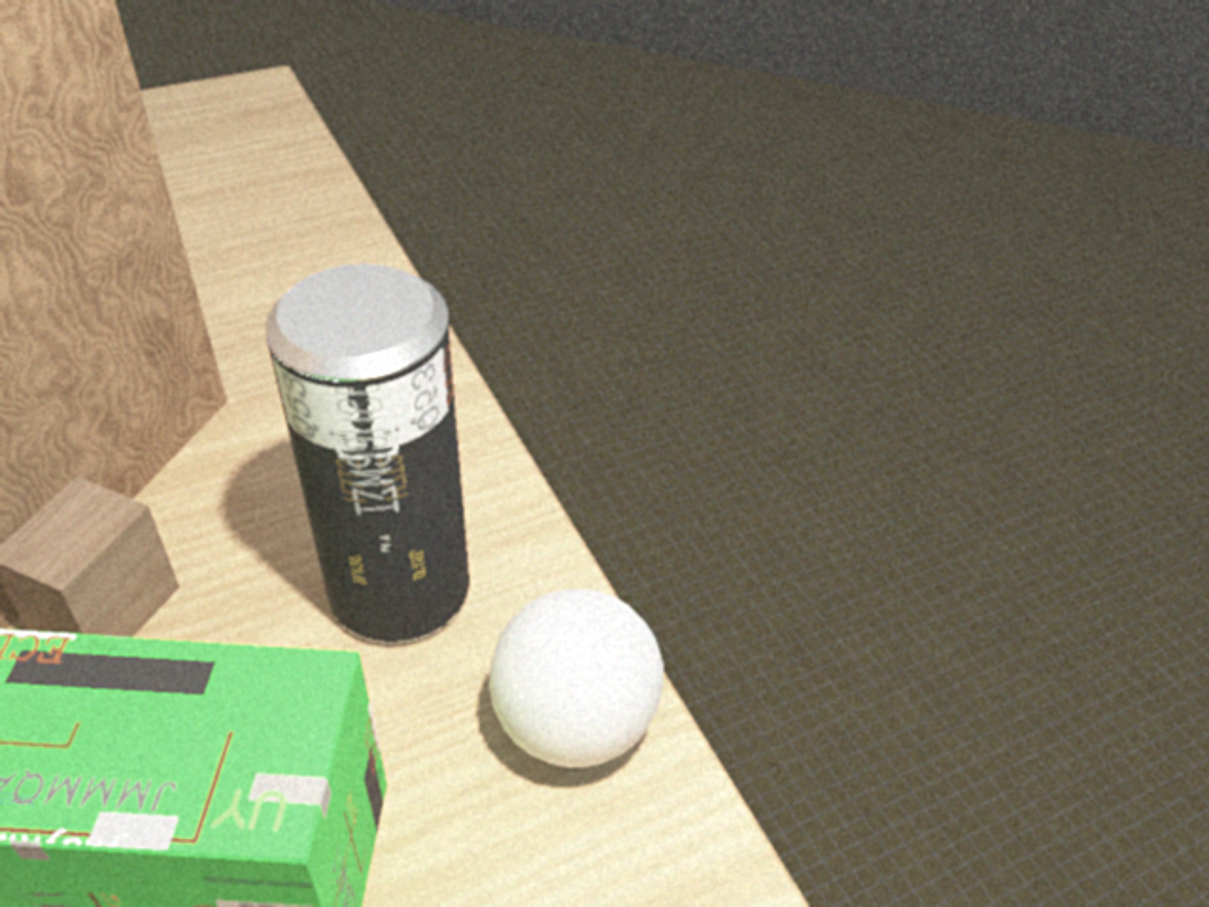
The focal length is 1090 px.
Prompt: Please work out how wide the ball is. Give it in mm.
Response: 54

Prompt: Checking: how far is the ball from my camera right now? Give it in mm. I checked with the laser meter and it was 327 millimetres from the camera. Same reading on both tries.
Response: 327

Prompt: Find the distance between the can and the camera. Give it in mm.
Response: 321

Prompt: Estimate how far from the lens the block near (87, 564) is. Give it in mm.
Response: 359

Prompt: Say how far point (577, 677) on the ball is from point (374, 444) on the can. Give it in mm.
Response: 92

